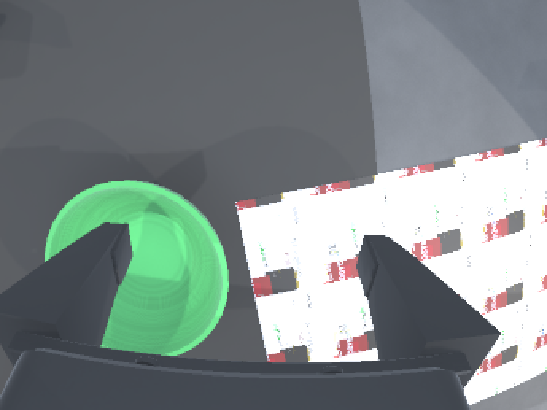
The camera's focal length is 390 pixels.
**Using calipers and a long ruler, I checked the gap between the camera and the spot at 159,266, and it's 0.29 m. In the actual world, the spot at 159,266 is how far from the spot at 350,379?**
Approx. 0.235 m.

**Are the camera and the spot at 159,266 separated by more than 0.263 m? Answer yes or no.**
Yes.

